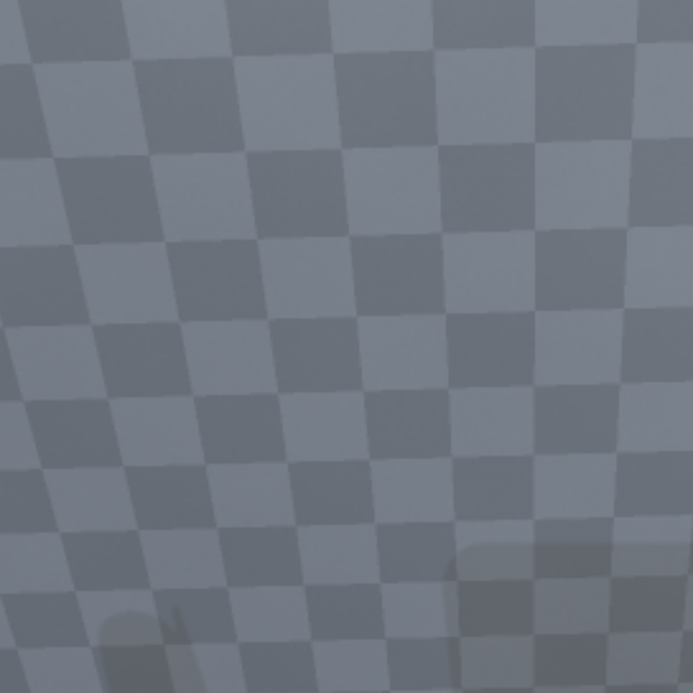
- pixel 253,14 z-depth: 5.2 inches
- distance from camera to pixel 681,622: 6.9 inches
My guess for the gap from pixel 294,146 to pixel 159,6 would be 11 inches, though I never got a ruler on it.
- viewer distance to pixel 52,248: 5.9 inches
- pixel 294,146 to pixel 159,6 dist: 0.8 inches
